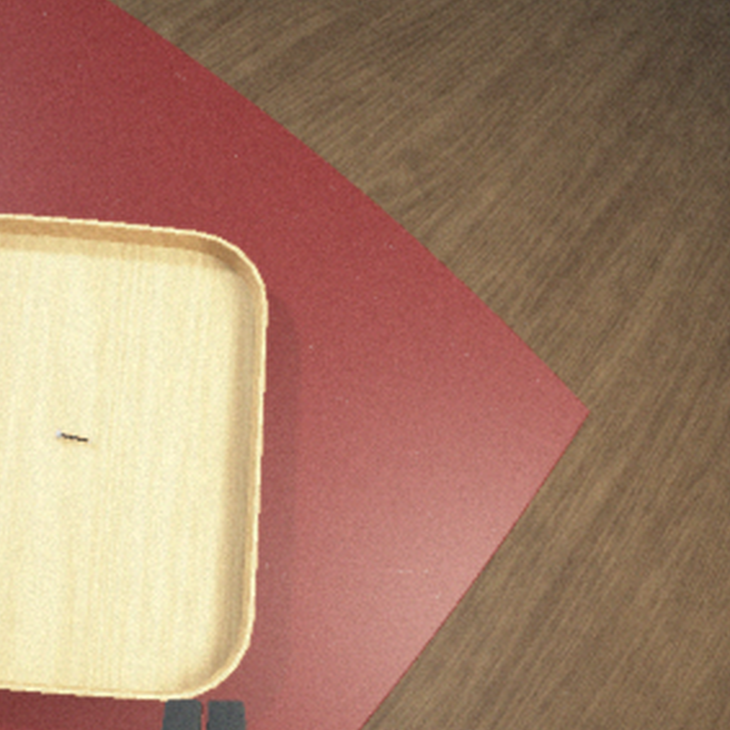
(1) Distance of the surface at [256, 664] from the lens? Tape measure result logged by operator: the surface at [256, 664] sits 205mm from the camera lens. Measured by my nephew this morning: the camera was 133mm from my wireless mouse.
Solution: 205mm from the camera.
